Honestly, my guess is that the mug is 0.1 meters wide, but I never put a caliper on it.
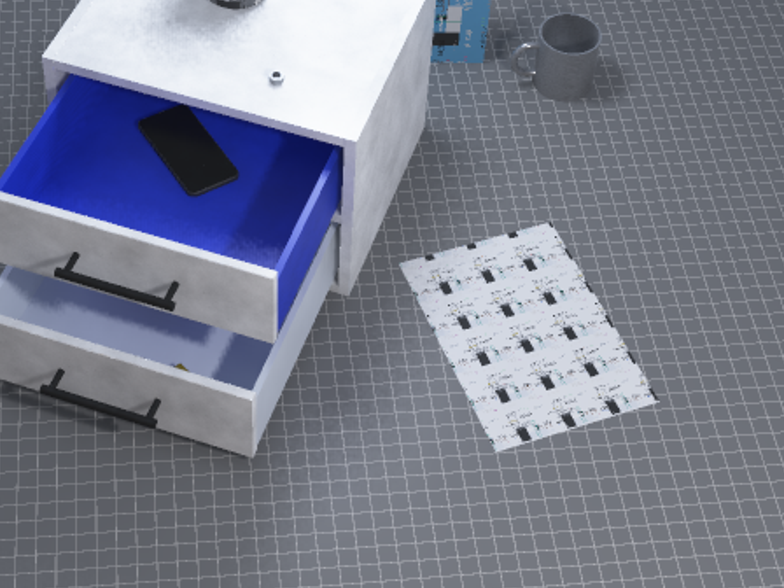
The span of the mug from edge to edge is 0.11 meters.
